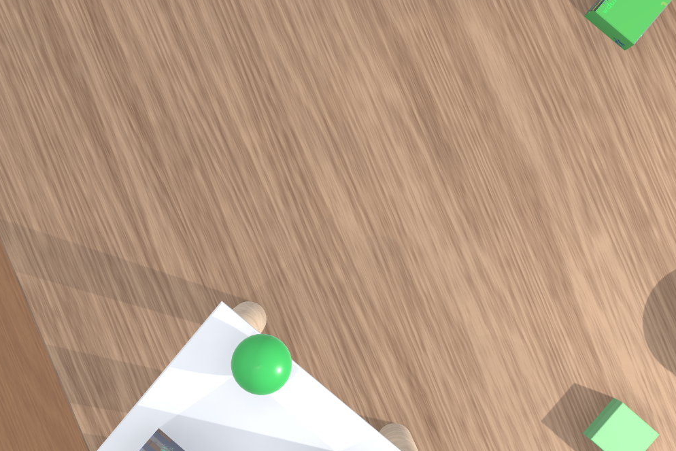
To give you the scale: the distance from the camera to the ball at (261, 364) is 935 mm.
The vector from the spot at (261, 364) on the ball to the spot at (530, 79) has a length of 440 mm.
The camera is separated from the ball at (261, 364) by 935 mm.
